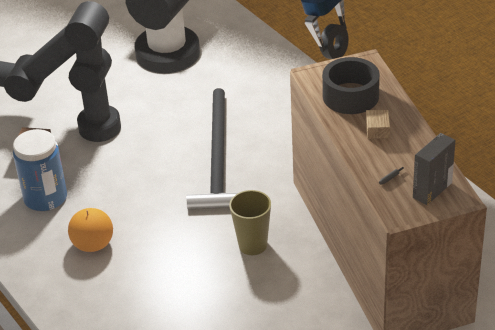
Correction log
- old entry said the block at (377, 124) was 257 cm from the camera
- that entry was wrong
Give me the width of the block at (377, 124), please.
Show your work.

Distance: about 207.0 cm
Edges: (366, 124), (389, 123)
Size in the image = sqrt((389 - 366)^2 + (124 - 123)^2) = 23 px
Focal length: about 1260 px
Actual size = distance * size in the image / focal length = 207.0 * 23 / 1260 = 3.8 cm
